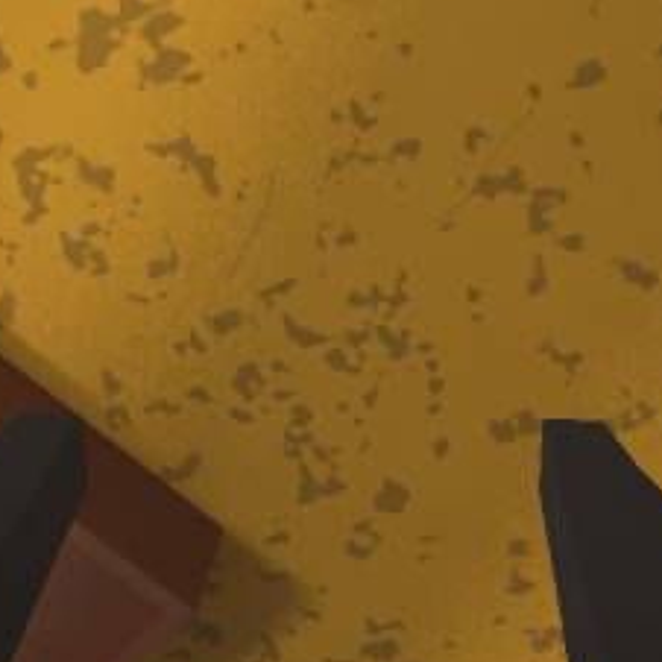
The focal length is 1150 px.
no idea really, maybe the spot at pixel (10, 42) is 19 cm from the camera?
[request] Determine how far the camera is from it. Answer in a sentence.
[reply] The range from the camera to the spot at pixel (10, 42) is 22.4 cm.
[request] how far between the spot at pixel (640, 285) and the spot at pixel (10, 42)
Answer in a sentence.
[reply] The distance from the spot at pixel (640, 285) to the spot at pixel (10, 42) is 13.5 cm.
